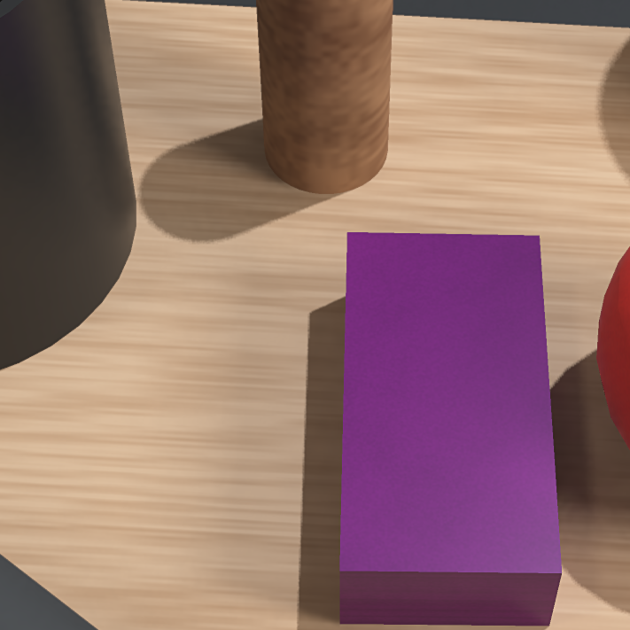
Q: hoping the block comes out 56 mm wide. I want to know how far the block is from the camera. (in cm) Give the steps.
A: Real size: about 4.2 cm
Opposite edges: (342, 428), (552, 430)
Size in the image = sqrt((552 - 342)^2 + (430 - 428)^2) = 210 px
Focal length: about 1640 px
Depth = focal length * real size / size in the image = 1640 * 4.2 / 210 = 32.8 cm
